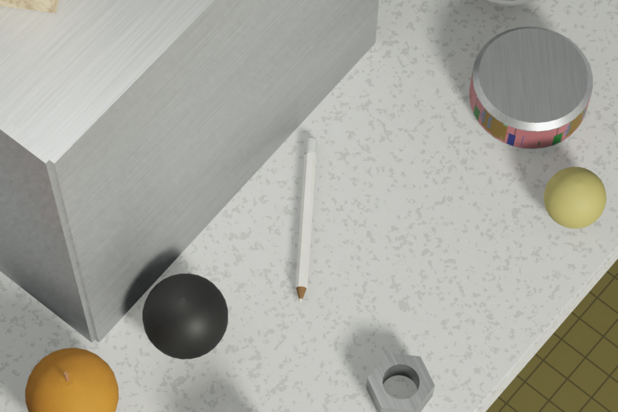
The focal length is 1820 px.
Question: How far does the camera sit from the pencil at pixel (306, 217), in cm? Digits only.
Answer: 125.9

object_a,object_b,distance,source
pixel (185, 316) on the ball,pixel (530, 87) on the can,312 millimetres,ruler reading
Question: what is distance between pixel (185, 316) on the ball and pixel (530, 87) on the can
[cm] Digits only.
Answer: 31.2

